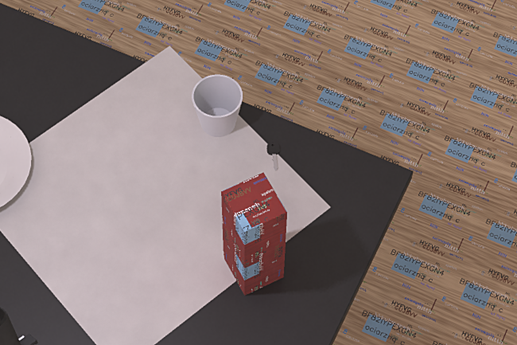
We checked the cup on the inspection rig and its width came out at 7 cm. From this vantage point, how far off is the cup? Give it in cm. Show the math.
Actual size = 7.0 cm, as given
Opposite edges: (194, 105), (240, 105)
Size in the image = 240 - 194 = 46 px
Focal length ≈ 1300 px
Distance from the camera = focal length * actual size / size in the image = 1300 * 7.0 / 46 = 197.8 cm
